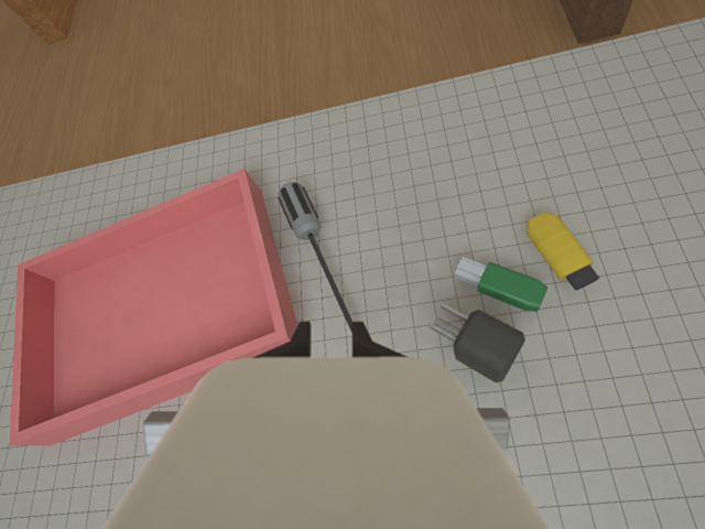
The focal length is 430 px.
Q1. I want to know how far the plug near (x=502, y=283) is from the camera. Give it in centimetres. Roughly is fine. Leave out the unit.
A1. 24

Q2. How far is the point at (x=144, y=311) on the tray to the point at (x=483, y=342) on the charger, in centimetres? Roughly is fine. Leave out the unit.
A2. 23

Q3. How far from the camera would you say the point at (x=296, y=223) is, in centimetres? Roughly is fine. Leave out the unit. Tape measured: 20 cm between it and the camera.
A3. 20

